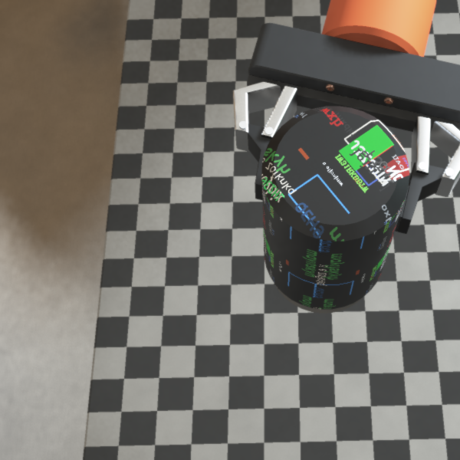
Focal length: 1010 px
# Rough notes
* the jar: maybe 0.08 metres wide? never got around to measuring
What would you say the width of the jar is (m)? 0.071
